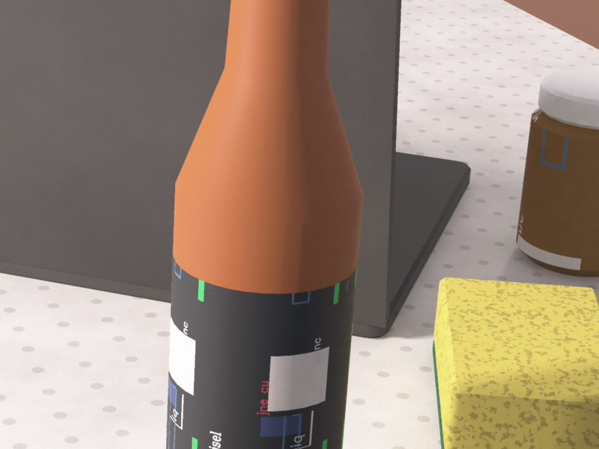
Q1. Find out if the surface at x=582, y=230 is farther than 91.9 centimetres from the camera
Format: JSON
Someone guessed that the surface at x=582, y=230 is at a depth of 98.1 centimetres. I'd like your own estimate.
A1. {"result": false}

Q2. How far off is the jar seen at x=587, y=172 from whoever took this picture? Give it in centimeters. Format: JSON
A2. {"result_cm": 77}

